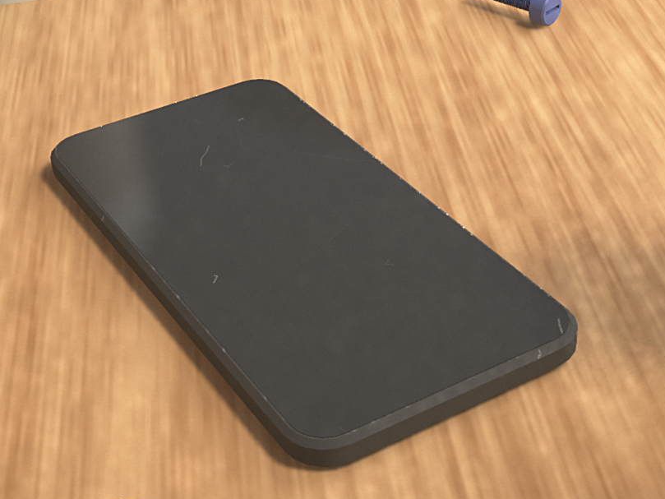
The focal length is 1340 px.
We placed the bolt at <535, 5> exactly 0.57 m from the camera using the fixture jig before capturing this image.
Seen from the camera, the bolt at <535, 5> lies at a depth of 0.57 m.
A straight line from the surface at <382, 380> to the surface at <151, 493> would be 0.07 m long.
